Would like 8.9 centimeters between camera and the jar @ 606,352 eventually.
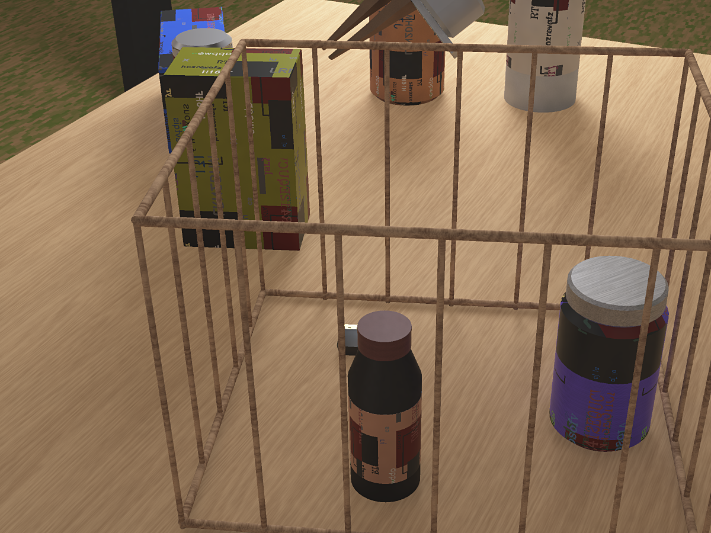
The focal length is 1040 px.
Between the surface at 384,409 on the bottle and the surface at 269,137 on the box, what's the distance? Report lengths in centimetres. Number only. 30.3
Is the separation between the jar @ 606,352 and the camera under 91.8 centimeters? yep
